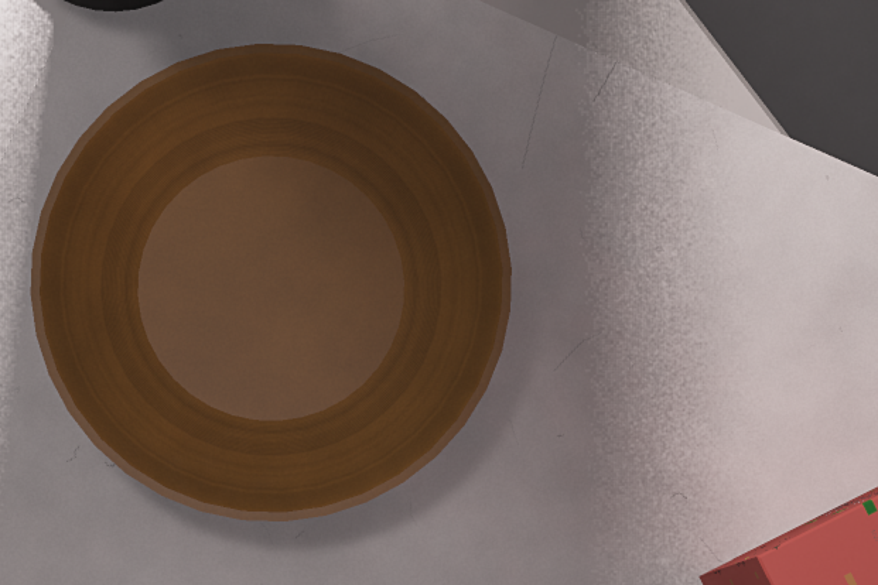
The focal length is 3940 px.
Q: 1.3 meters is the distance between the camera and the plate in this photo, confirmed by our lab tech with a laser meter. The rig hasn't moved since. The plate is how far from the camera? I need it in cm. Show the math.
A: Distance from the camera = 130.0 cm (your figure)
No estimate is needed, so the answer is 130.0 cm.
